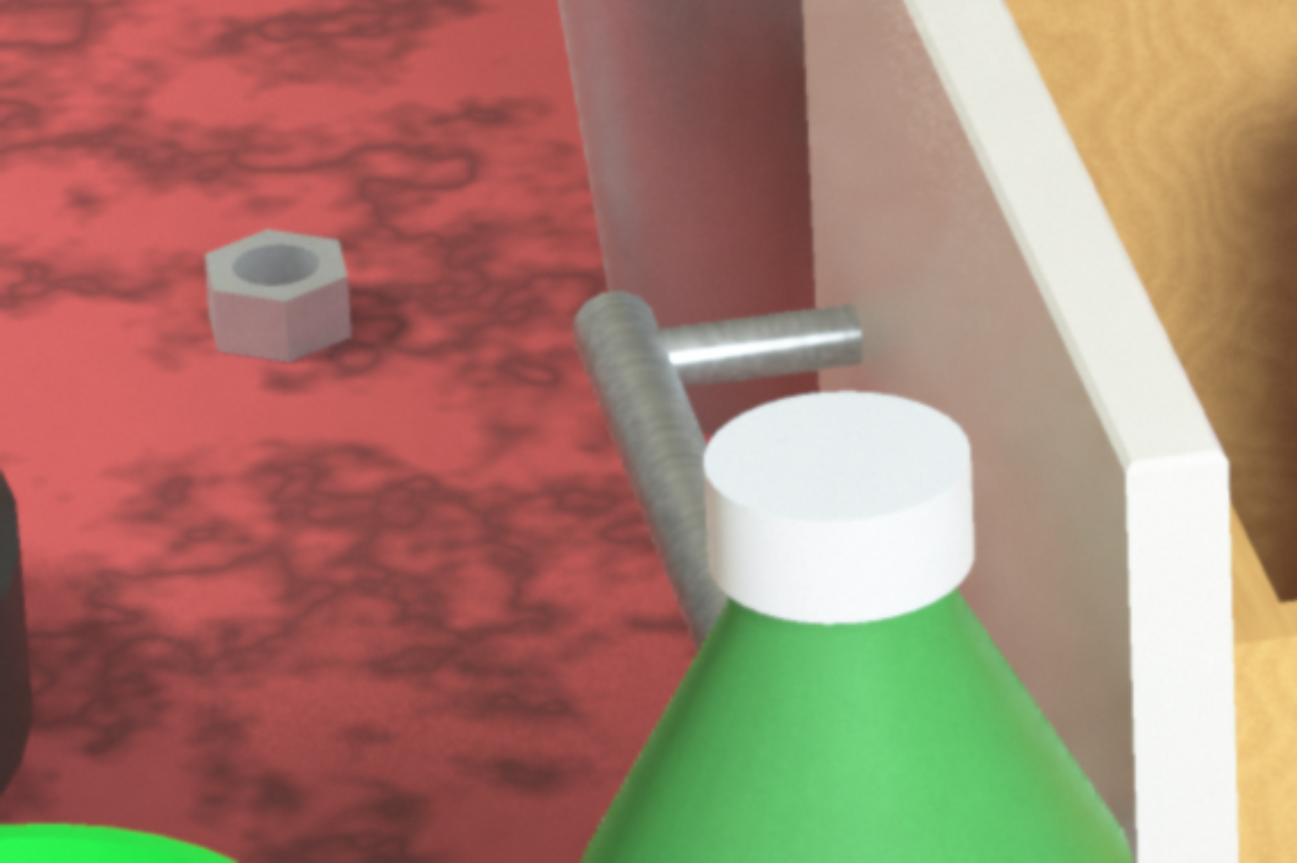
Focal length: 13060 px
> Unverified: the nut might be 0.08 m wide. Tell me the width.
about 0.02 m
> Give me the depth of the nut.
about 1.86 m
